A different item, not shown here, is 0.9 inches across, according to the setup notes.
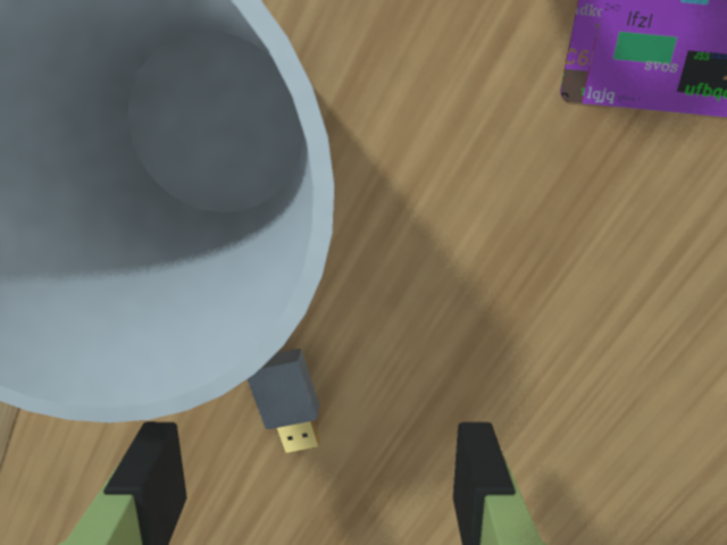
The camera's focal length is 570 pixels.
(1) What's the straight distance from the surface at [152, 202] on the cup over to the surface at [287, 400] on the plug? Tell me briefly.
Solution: I'd say 3 inches.
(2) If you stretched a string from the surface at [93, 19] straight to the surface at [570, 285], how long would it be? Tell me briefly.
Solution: It's about 5.8 inches.
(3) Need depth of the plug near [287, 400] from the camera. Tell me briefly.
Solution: That's 7.4 inches.
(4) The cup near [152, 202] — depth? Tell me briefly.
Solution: 6.3 inches.
